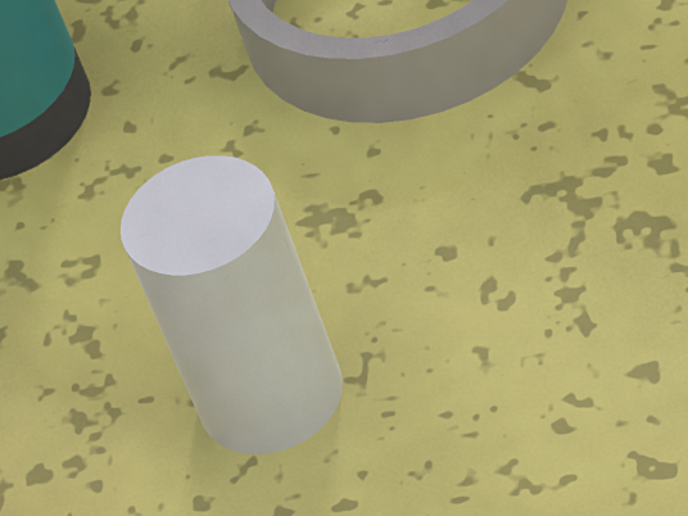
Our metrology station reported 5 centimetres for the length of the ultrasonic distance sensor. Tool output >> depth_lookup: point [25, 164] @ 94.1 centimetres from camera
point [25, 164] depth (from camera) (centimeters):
94.1
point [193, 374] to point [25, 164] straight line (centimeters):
15.6
